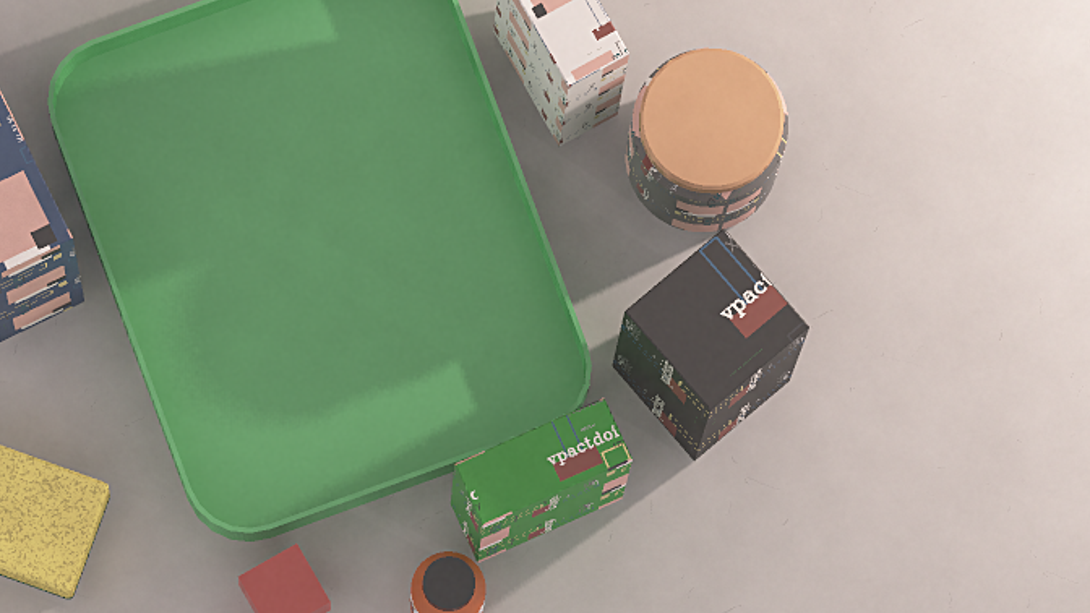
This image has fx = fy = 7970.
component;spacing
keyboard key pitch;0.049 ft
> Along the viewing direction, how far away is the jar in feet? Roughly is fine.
About 15 ft
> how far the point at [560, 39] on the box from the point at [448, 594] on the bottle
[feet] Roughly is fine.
About 1 ft
